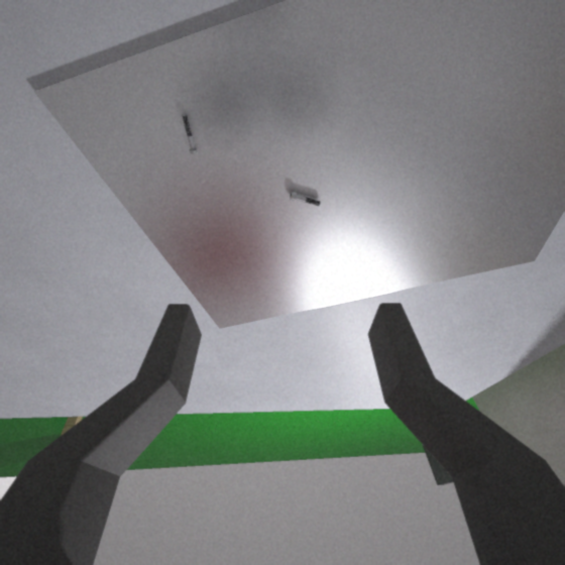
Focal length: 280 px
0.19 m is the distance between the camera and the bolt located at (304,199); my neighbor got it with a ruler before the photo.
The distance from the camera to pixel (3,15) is 0.12 m.
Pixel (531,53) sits 0.14 m from the camera.
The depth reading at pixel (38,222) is 0.2 m.
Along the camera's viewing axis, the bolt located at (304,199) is 0.19 m out.
